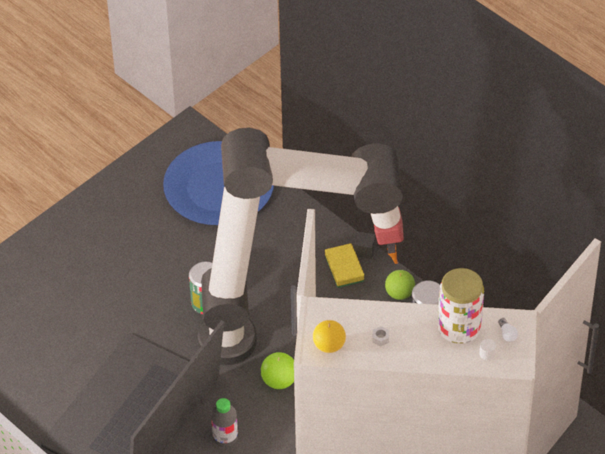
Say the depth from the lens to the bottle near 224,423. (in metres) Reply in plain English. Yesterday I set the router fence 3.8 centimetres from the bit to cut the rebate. 5.02 metres.
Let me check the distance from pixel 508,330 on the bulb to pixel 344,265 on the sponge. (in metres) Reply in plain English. approx 0.95 metres
